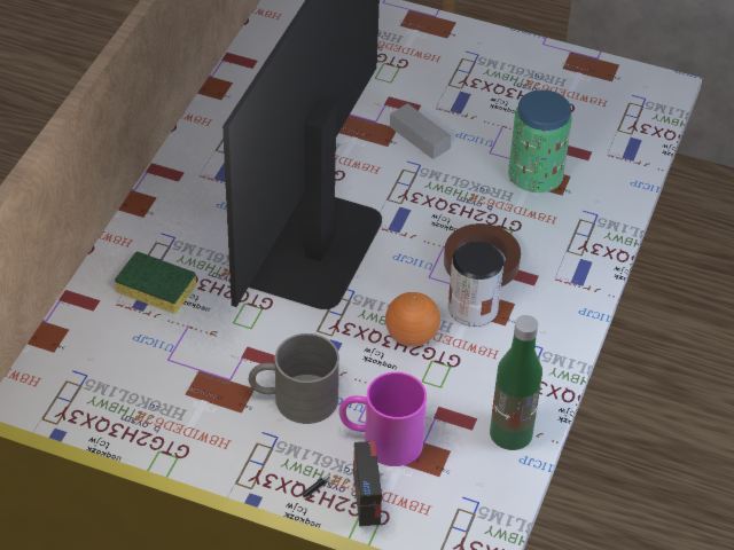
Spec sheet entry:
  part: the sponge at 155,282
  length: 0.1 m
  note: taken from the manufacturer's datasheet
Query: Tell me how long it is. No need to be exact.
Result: 0.1 m.
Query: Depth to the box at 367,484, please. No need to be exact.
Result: 2.1 m.
